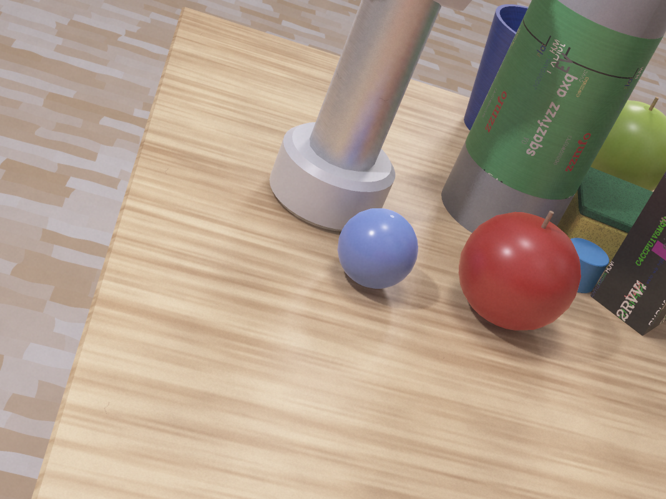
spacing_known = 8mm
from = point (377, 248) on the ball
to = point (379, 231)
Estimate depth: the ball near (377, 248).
461mm
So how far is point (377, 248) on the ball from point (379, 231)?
8mm
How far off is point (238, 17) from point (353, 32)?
1970mm
